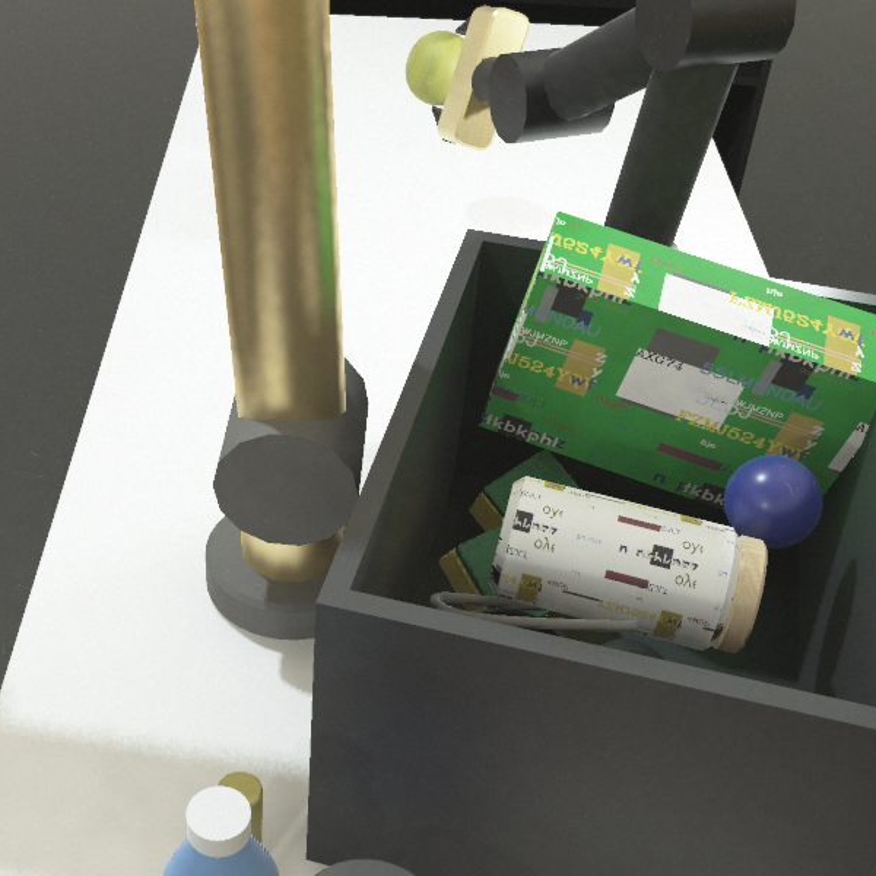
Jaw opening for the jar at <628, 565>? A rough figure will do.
7 cm.
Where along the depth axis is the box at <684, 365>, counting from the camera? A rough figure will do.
87 cm.
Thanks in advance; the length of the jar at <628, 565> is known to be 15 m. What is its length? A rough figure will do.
That 15 m doesn't fit this picture. I'd estimate 15 cm.
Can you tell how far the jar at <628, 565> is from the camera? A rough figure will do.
77 cm.
